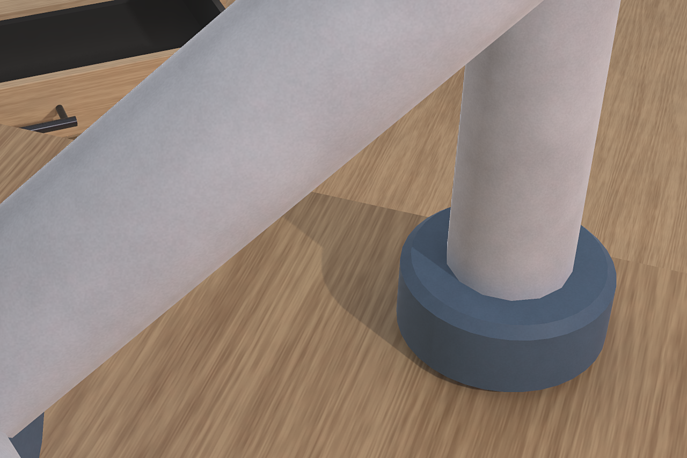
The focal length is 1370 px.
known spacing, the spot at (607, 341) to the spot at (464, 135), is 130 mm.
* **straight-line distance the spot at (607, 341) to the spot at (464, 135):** 130 mm.
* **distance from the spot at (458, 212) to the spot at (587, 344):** 79 mm.
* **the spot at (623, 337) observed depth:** 608 mm.
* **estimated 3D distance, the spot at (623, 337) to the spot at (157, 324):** 207 mm.
